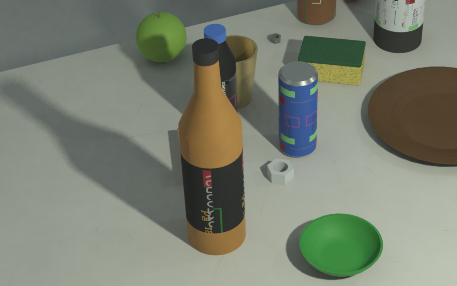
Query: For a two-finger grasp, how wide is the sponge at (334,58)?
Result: 0.07 m
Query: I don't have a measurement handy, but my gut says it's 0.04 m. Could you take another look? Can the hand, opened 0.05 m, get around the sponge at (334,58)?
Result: No
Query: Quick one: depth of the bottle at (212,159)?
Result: 1.28 m
